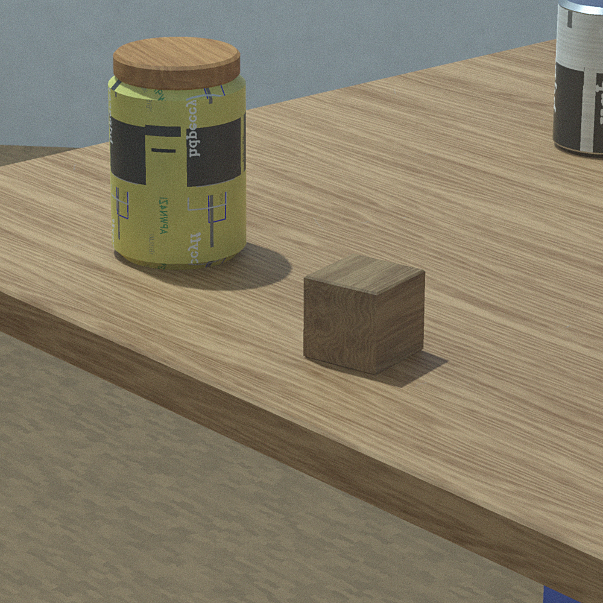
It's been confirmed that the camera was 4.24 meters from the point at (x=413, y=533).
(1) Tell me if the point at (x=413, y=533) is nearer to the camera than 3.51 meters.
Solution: No
